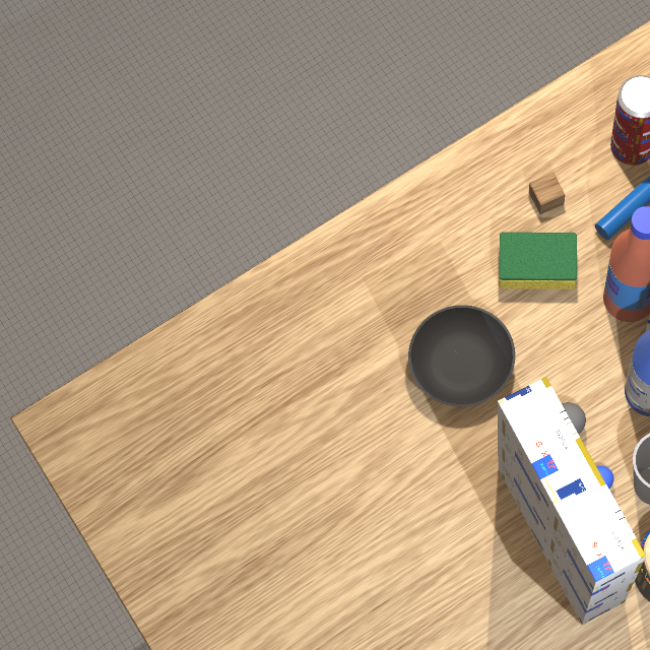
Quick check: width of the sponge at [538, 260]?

roughly 0.09 meters

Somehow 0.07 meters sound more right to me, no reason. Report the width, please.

roughly 0.09 meters

